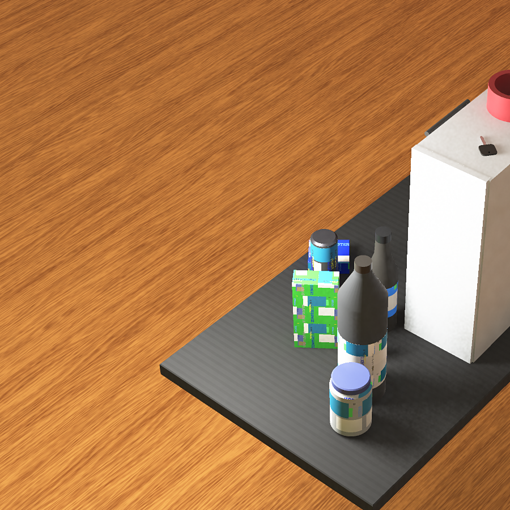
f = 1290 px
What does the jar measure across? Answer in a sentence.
It measures about 0.07 metres.
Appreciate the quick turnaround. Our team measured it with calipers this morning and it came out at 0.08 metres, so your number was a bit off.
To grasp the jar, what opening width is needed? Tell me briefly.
0.08 metres
